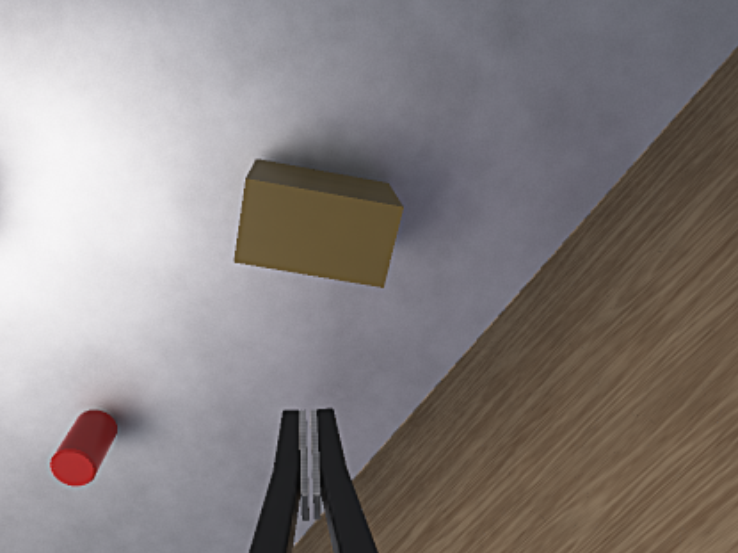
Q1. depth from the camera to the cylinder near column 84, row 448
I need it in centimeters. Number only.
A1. 32.9

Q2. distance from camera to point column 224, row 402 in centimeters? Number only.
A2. 37.2

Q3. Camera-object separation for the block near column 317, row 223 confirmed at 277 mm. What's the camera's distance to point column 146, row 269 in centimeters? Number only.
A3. 33.4

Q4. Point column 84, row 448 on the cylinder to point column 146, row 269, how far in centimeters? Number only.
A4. 11.4

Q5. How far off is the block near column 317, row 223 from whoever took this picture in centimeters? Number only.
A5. 27.7

